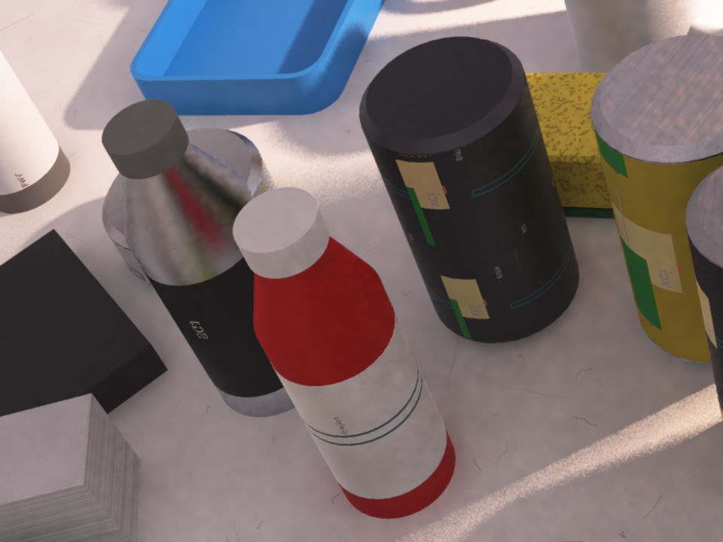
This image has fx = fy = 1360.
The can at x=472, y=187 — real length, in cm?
13.2 centimetres
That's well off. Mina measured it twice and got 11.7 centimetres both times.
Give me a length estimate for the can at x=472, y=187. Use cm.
11.7 centimetres
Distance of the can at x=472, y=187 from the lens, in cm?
45.8 centimetres
